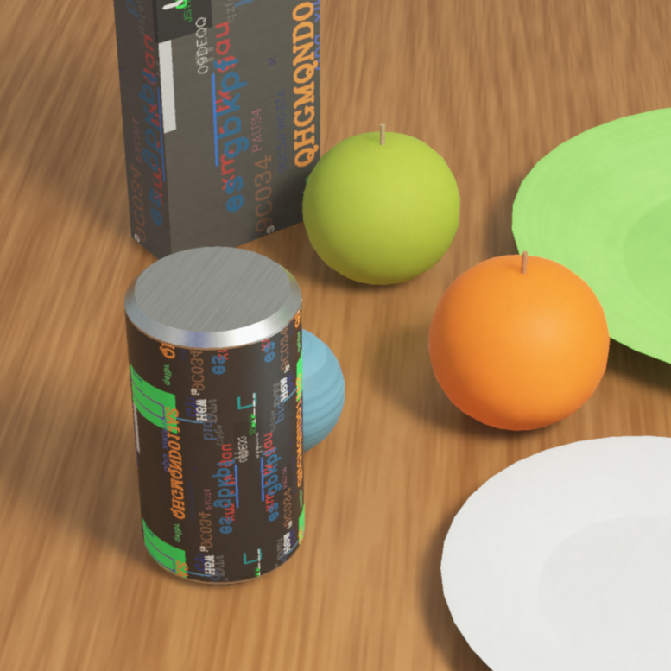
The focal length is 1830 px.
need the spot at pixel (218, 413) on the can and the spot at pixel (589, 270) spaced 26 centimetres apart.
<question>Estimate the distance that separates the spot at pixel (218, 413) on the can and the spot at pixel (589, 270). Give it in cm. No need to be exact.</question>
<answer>Roughly 29 centimetres.</answer>
